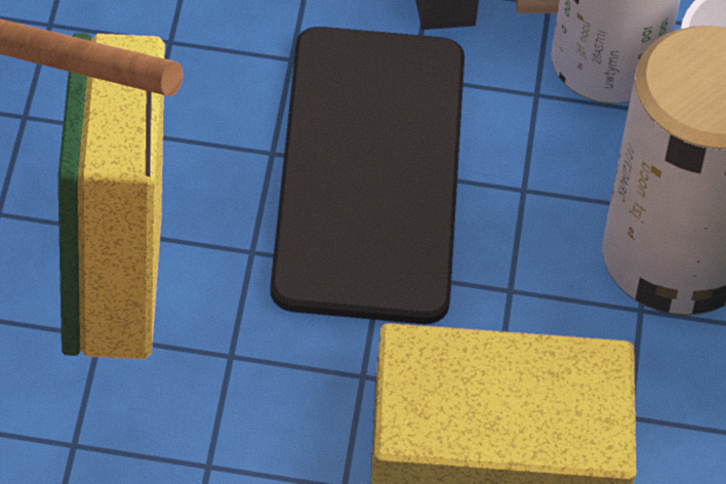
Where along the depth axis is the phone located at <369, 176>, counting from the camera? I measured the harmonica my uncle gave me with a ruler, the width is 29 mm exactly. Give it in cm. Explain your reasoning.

Actual span ≈ 7.7 cm
Endpoints: (283, 167), (456, 182)
Span in the image = sqrt((456 - 283)^2 + (182 - 167)^2) = 174 px
Focal length ≈ 3110 px
Distance from the camera = focal length * actual span / span in the image = 3110 * 7.7 / 174 = 137.6 cm
